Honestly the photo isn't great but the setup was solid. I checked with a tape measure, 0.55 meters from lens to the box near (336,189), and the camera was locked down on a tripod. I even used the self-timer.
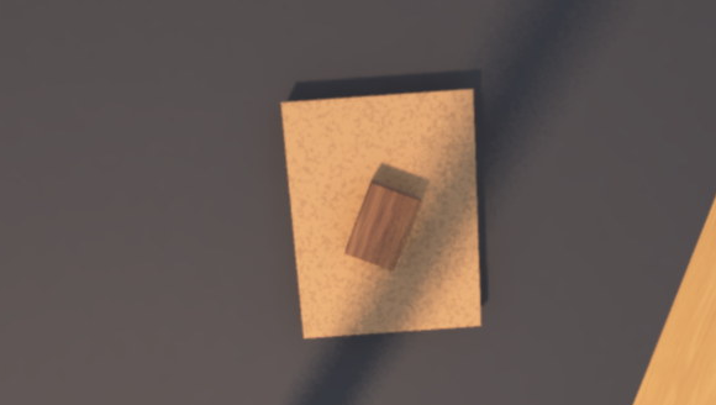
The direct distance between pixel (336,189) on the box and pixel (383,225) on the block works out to 0.063 meters.
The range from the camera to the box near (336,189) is 0.55 meters.
